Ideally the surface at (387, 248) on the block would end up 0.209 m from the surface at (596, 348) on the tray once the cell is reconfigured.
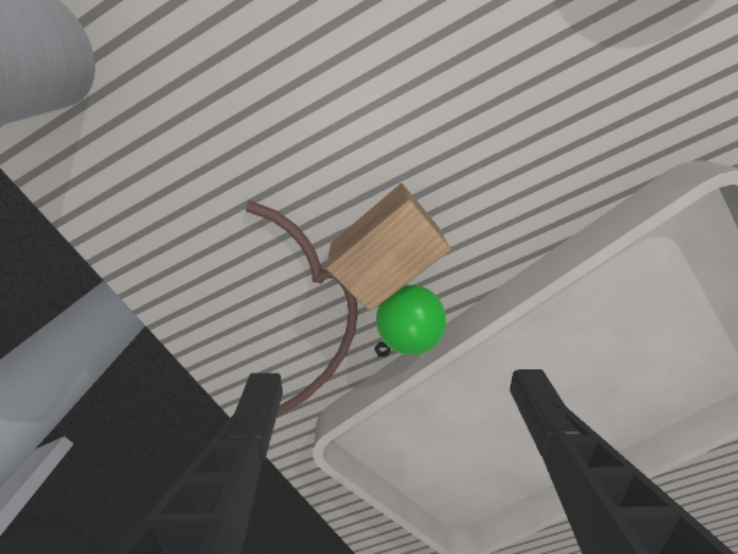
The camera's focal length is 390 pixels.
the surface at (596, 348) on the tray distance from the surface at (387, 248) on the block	0.18 m.
